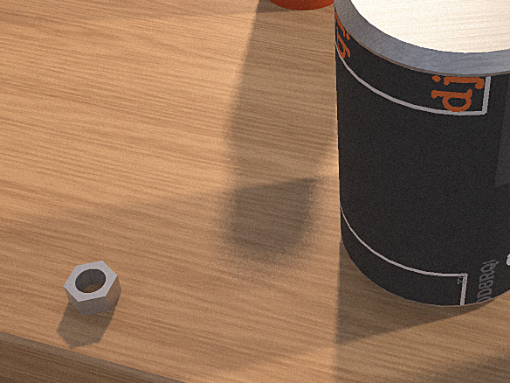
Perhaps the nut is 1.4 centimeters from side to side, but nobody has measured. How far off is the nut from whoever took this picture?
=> 33.6 centimeters.
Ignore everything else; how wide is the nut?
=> 1.8 centimeters.
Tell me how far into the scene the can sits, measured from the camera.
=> 25.9 centimeters.
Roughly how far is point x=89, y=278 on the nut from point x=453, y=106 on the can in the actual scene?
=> 15.2 centimeters.
